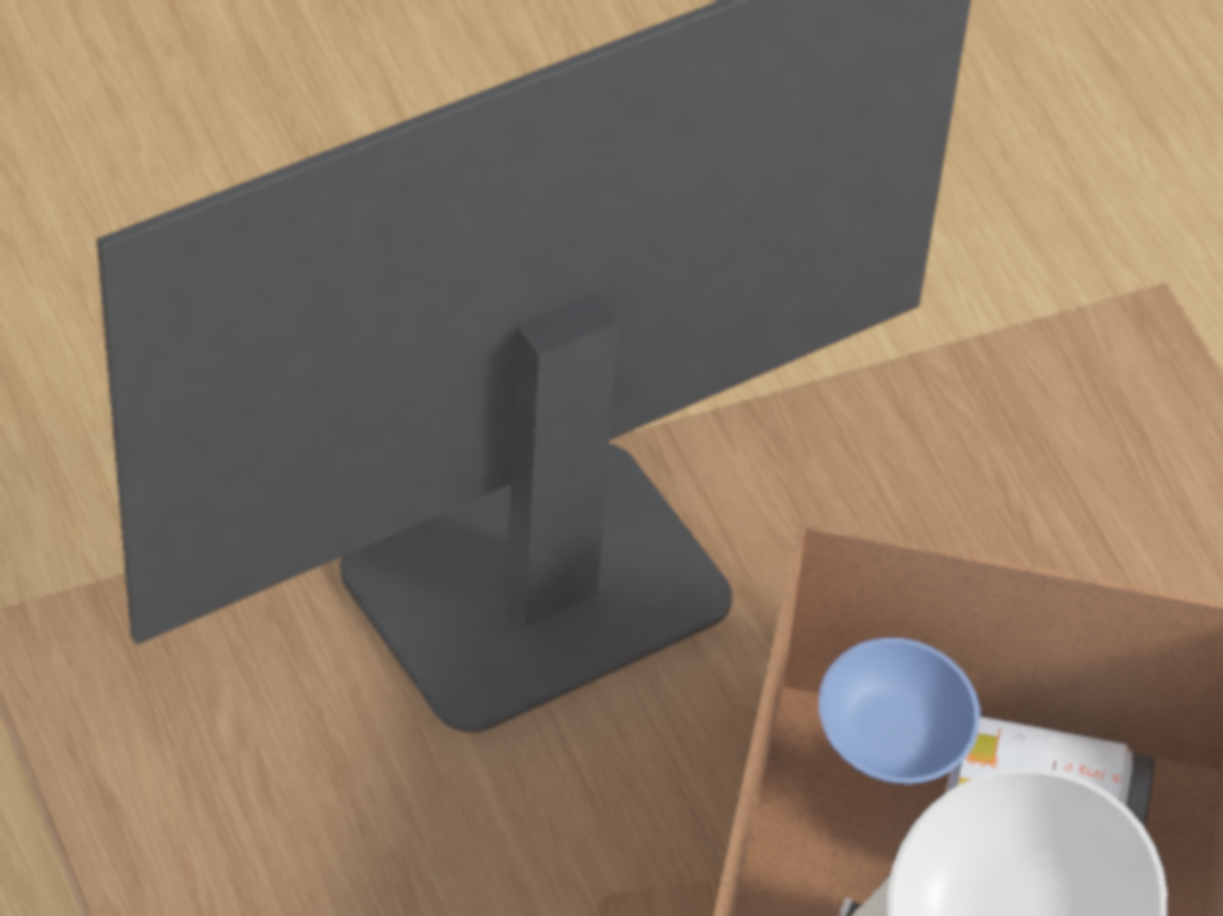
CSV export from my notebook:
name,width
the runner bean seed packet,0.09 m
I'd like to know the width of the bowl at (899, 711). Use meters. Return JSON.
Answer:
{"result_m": 0.1}
